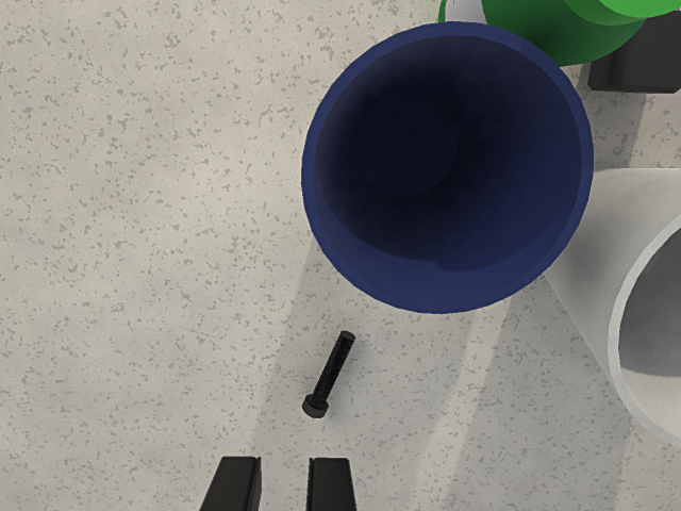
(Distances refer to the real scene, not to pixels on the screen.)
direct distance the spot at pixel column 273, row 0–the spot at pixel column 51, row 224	14 cm
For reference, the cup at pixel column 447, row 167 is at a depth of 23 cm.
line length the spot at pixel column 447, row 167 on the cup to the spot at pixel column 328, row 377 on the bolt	11 cm
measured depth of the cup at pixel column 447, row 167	23 cm
